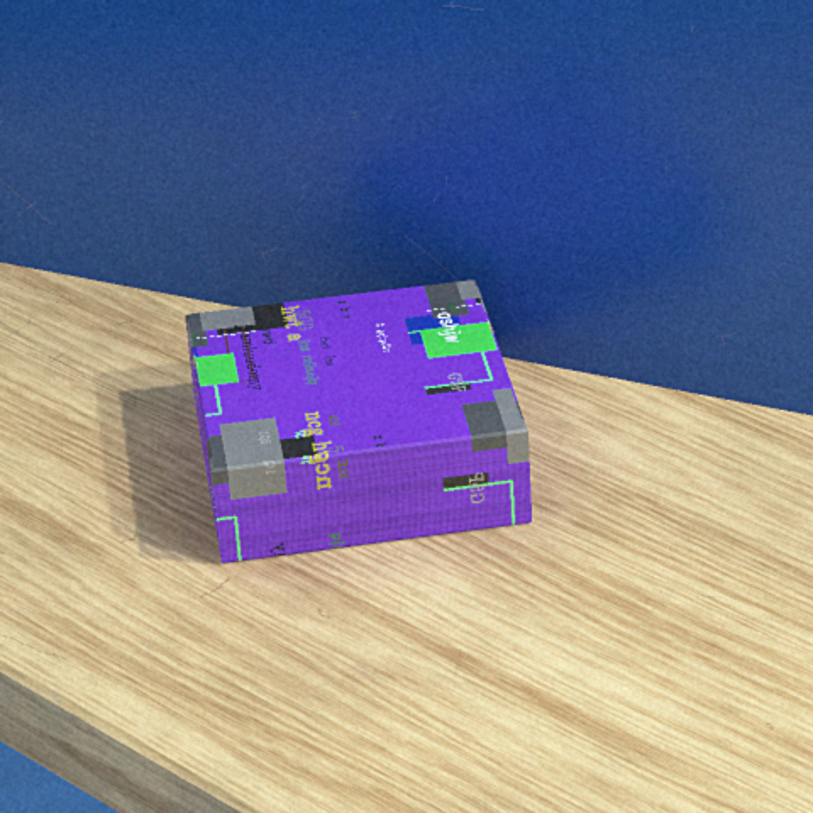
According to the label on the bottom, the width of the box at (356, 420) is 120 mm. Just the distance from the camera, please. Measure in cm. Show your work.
Actual size = 12.0 cm (as stated)
Opposite edges: (203, 439), (515, 398)
Size in pixels = sqrt((515 - 203)^2 + (439 - 398)^2) = 315 px
Focal length: about 2920 px
Distance from the camera = focal length * actual size / size in pixels = 2920 * 12.0 / 315 = 111.2 cm
